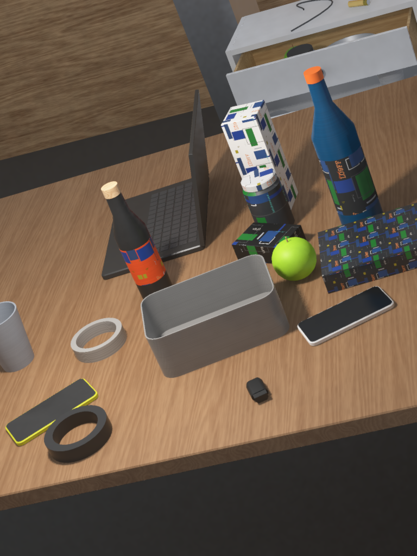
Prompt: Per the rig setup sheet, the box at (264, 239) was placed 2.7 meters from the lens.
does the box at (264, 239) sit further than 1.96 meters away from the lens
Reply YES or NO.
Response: YES.

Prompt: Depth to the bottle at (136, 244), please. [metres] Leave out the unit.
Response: 2.66

